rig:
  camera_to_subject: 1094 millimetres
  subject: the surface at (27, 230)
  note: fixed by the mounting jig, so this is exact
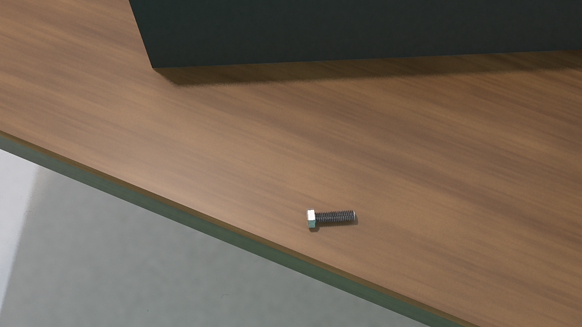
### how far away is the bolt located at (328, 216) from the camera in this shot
381 millimetres.

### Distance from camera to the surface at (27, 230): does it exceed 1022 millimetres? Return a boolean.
True

